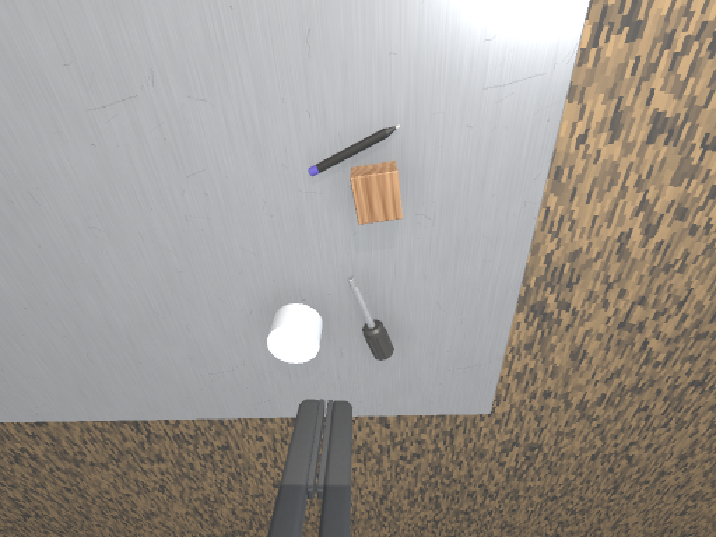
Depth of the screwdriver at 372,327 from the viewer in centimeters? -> 41.4 centimeters
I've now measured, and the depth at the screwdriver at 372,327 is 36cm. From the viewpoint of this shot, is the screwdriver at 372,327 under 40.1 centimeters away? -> yes
